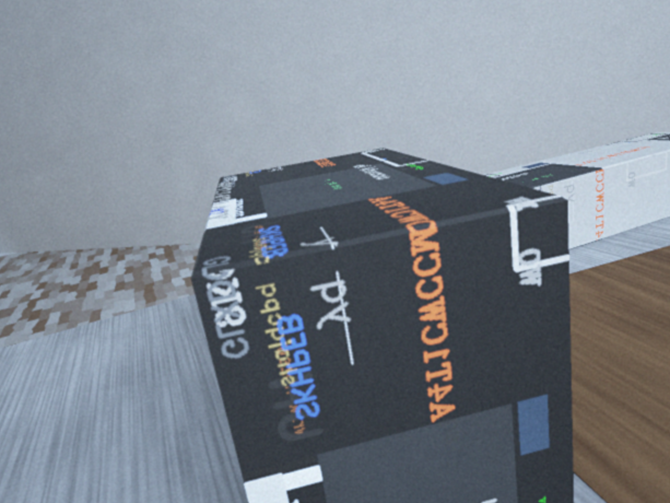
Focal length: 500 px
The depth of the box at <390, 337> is 9.1 cm.
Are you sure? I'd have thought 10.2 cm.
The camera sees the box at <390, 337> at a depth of 9.1 cm.
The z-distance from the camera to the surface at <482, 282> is 9.2 cm.
